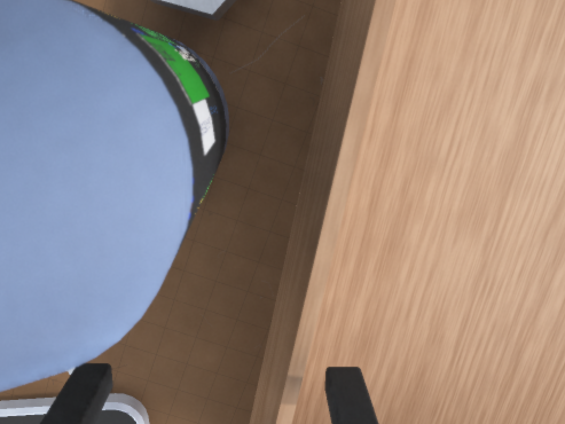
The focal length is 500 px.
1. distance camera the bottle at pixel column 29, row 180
41 millimeters
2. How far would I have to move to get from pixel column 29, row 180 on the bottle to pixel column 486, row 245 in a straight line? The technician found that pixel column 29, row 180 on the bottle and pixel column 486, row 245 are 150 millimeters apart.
150 millimeters
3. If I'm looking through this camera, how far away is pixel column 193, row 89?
92 millimeters
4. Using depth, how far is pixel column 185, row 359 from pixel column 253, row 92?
95 millimeters
